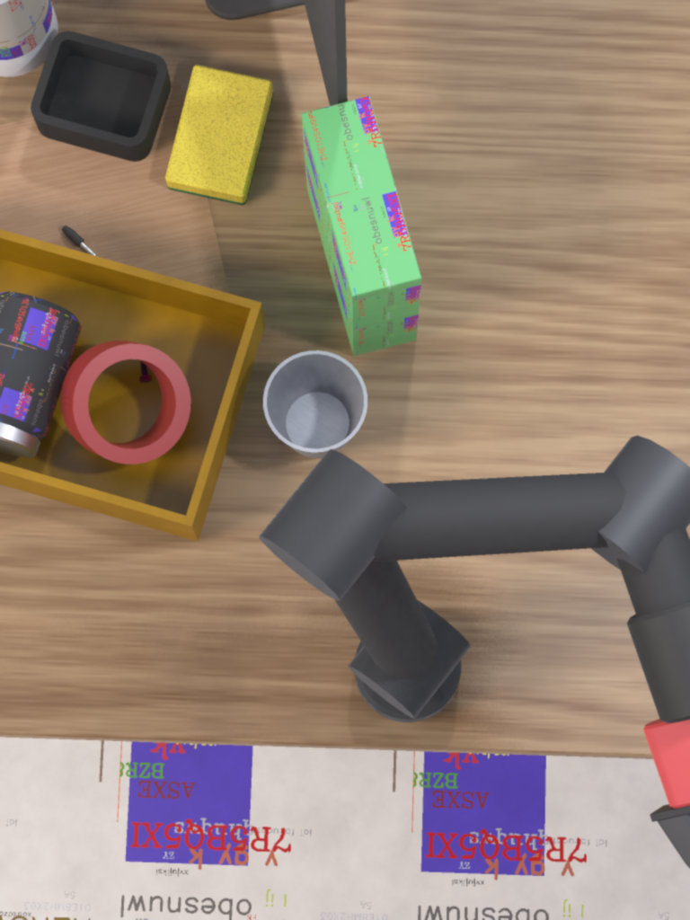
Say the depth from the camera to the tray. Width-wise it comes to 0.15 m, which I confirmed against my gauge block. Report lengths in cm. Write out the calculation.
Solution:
Real span ≈ 15.0 cm (given)
Edge pixels: (40, 79), (163, 113)
Apparent span = sqrt((163 - 40)^2 + (113 - 79)^2) = 128 px
Focal length ≈ 2290 px
Distance = focal length * real span / apparent span = 2290 * 15.0 / 128 = 268.4 cm
